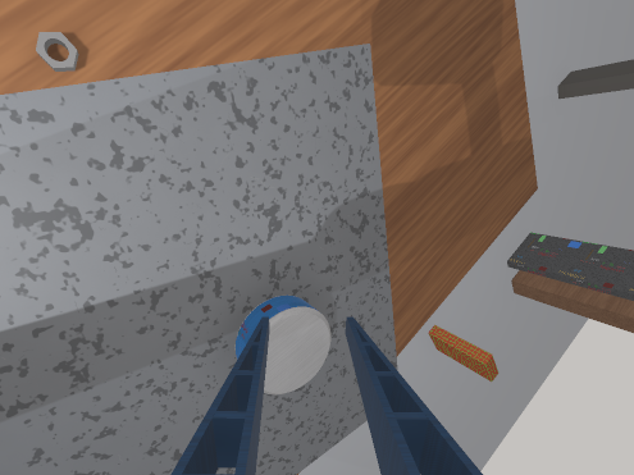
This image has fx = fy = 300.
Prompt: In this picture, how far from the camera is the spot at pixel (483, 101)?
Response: 37.8 cm

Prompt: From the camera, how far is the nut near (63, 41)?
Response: 15.2 cm

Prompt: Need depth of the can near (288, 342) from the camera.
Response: 24.6 cm

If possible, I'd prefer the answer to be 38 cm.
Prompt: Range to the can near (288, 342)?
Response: 24.6 cm

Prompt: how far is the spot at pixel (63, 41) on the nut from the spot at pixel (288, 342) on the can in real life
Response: 24 cm

